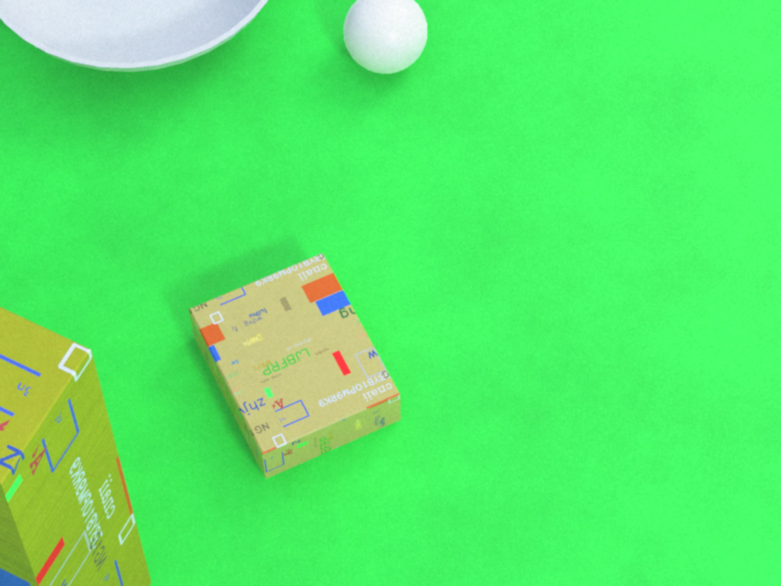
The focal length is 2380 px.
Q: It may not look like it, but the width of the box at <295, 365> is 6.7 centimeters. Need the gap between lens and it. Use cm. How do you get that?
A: Physical size ≈ 6.7 cm (from the question)
Endpoints: (225, 398), (364, 329)
Apparent size = sqrt((364 - 225)^2 + (398 - 329)^2) = 155 px
Distance from the camera = focal length * physical size / apparent size = 2380 * 6.7 / 155 = 102.9 cm
